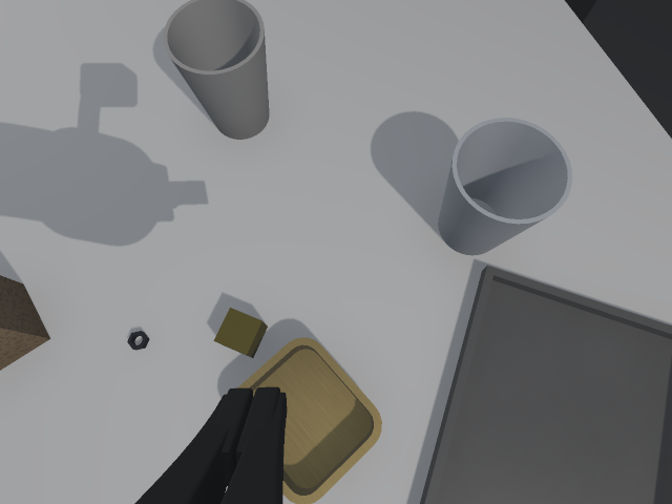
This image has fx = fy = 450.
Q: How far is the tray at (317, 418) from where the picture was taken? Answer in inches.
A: 13 inches.
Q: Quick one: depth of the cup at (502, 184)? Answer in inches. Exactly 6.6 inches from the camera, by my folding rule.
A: 6.6 inches.
